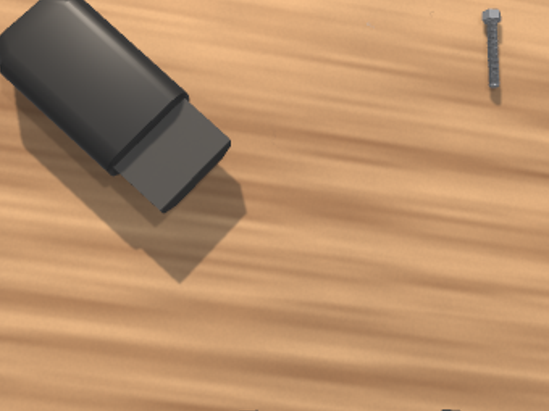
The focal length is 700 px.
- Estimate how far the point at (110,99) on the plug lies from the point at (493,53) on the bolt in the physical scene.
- Approx. 10 cm.
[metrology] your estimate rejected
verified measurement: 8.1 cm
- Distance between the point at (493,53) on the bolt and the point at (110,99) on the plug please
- 8.1 cm.
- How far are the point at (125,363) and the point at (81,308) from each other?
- Approx. 1.4 cm.
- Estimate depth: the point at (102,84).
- Approx. 13.5 cm.
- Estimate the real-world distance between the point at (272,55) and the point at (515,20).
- Approx. 5.6 cm.
